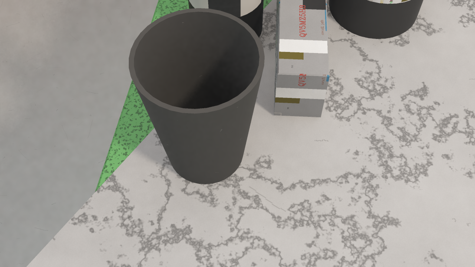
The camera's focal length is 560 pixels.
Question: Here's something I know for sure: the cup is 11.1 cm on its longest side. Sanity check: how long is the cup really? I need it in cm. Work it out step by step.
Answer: Real size = 11.1 cm, as given
Answer: 11.1 cm
